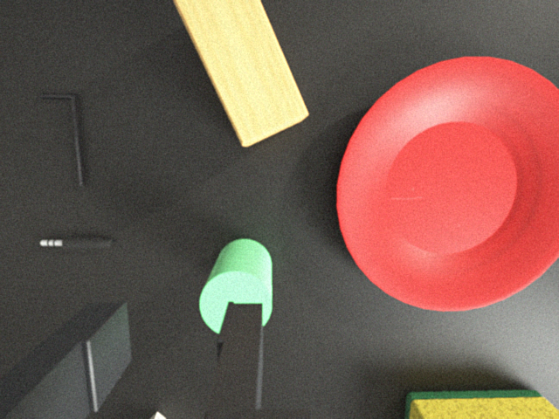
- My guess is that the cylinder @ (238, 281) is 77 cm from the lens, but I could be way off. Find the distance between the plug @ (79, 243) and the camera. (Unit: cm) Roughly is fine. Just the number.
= 20
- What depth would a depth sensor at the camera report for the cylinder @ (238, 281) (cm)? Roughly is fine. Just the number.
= 15
